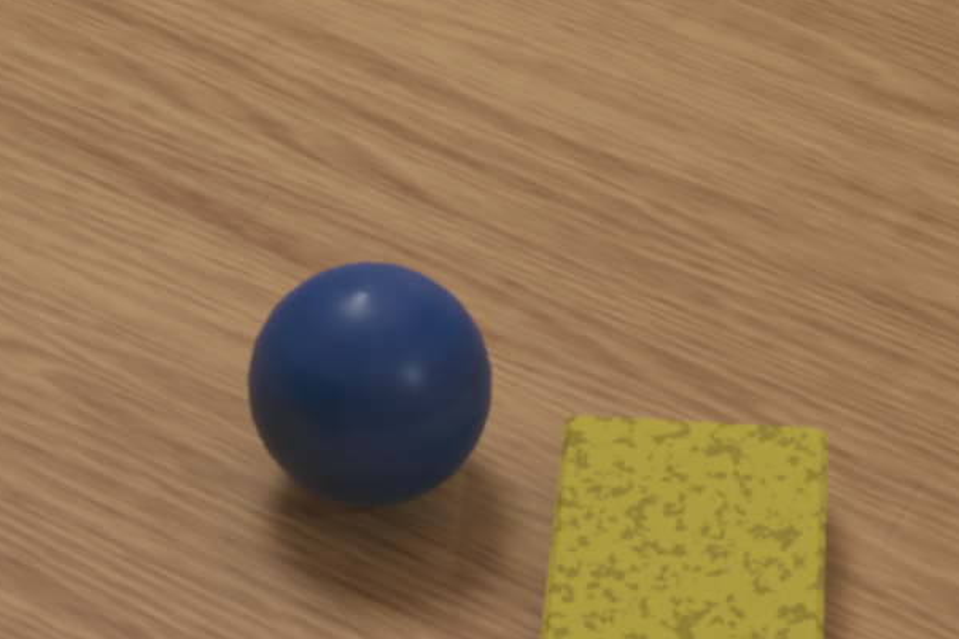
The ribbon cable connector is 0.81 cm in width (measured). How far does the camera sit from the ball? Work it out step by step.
Real size ≈ 6.5 cm
Edges: (248, 384), (490, 384)
Apparent size = 490 − 248 = 242 px
Focal length ≈ 3360 px
Distance = focal length × real size / apparent size = 3360 × 6.5 / 242 = 90.2 cm
